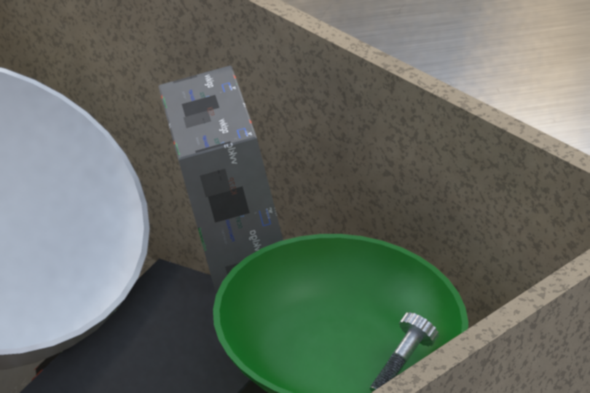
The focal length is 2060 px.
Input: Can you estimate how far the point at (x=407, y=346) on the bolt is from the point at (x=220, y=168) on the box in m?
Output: 0.129 m.
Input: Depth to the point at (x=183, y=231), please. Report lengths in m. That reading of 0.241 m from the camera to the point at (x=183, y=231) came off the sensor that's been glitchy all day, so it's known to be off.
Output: 1.246 m.
